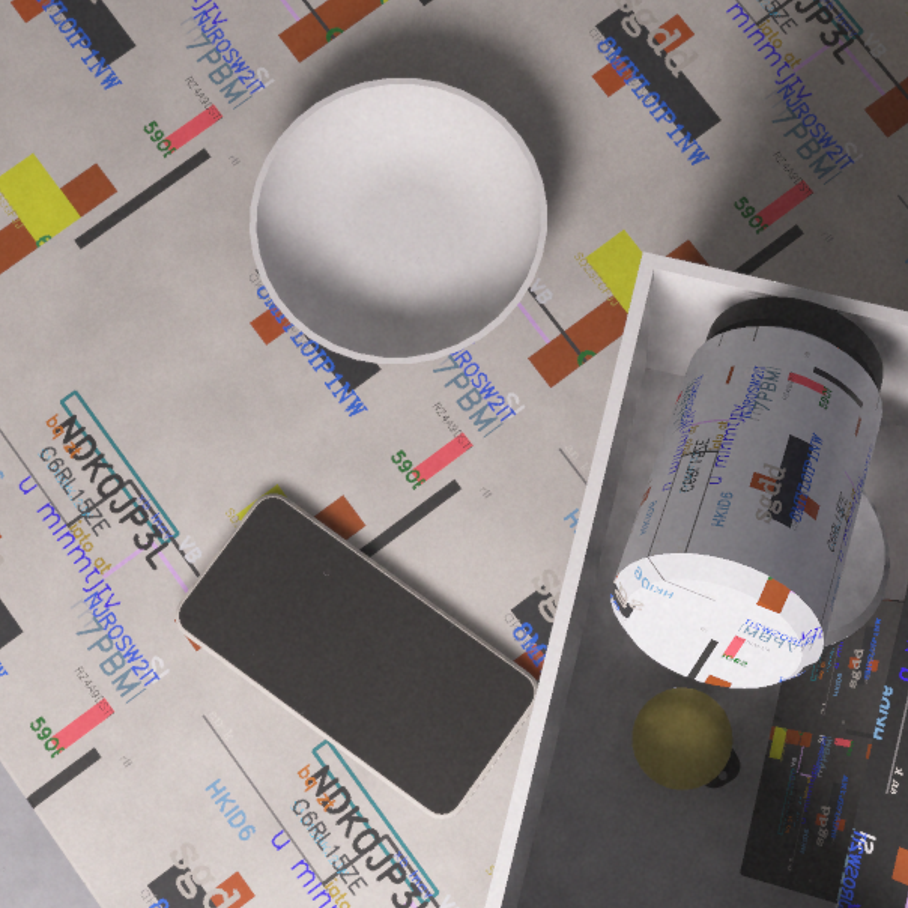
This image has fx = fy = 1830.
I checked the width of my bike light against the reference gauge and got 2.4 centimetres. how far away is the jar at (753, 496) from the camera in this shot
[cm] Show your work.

Physical span ≈ 7.1 cm
Endpoints: (657, 458), (854, 524)
Span in pixels = √((854 - 657)² + (524 - 458)²) = 208 px
Depth = focal length · physical span / span in pixels = 1830 · 7.1 / 208 = 62.5 cm
